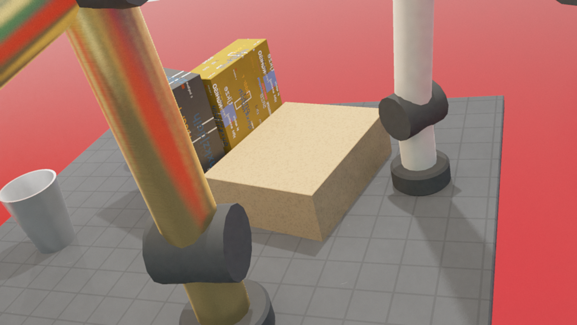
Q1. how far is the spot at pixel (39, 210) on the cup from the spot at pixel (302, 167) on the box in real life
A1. Close to 16 inches.

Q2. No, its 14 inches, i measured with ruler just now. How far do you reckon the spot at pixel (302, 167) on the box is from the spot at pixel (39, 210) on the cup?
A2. That's given as 14 inches.

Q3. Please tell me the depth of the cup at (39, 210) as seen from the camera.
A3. It's 31 inches away.

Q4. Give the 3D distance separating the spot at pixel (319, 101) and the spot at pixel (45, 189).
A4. 81 inches

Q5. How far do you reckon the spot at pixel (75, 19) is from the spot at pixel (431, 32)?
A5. Straight line: 15 inches.

